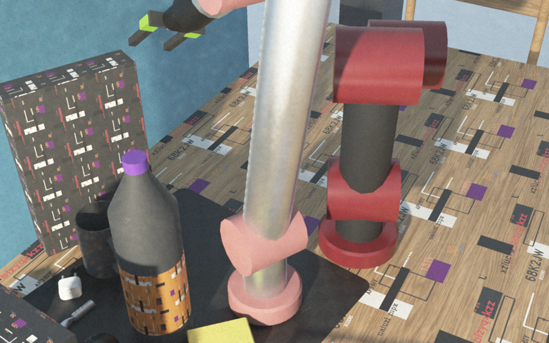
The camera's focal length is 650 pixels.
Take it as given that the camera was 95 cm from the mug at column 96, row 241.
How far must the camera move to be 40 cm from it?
That comes to 55 cm.
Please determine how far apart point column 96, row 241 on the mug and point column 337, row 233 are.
Straight-line distance, point column 96, row 241 on the mug to point column 337, row 233: 36.6 cm.
